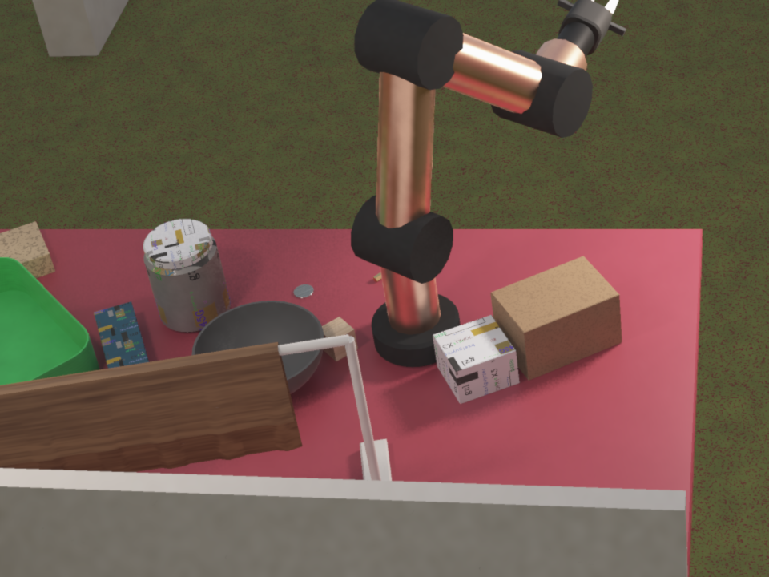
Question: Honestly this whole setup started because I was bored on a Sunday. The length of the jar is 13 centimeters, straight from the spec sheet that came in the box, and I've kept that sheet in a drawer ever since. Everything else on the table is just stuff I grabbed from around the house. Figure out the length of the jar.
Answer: It's 13 centimeters.

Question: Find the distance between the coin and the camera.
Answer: 198 centimeters from the camera.

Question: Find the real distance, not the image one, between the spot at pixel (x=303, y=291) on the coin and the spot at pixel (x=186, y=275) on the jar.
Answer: Straight line: 16 centimeters.

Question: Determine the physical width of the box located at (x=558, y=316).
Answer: 13 centimeters

